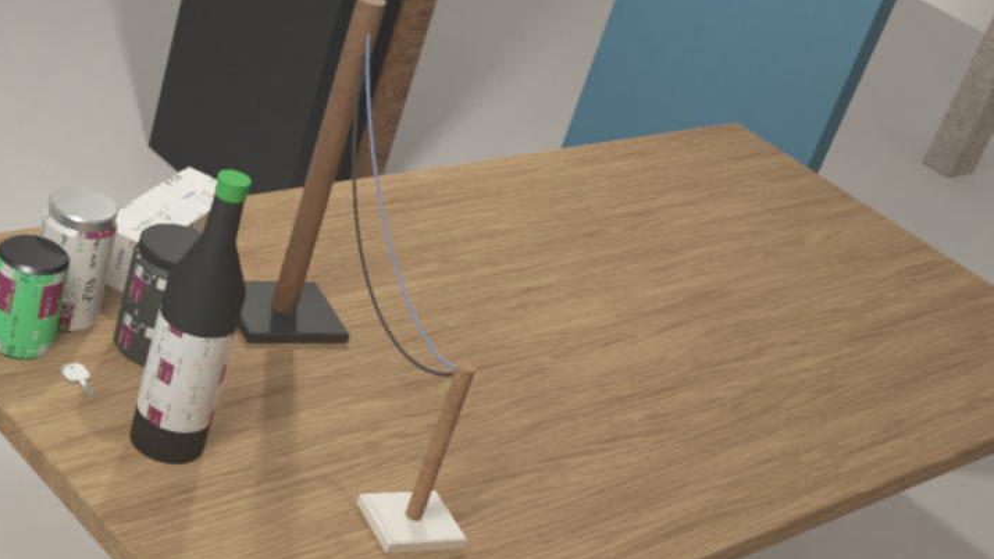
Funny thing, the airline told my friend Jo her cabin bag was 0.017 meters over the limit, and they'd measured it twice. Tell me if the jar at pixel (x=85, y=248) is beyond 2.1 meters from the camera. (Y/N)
N
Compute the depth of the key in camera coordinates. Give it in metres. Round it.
1.8 meters
